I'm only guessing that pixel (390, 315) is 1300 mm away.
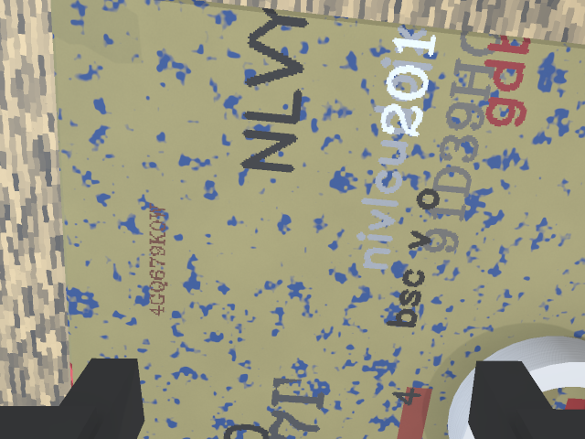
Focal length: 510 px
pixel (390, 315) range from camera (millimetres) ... 268
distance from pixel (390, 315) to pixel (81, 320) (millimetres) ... 160
